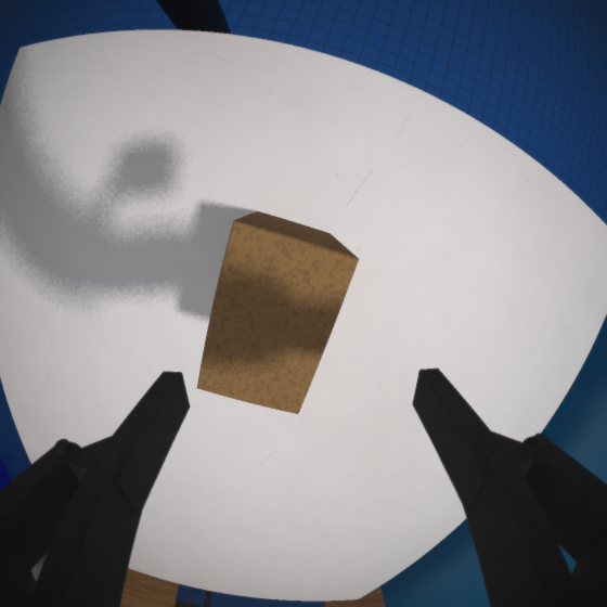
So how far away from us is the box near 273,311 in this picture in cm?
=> 12.9 cm.
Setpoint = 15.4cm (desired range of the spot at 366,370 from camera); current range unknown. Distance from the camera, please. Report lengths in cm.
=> 25.6 cm.
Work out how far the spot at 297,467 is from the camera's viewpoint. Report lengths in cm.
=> 29.7 cm.
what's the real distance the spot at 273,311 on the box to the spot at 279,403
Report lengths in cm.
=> 5 cm.
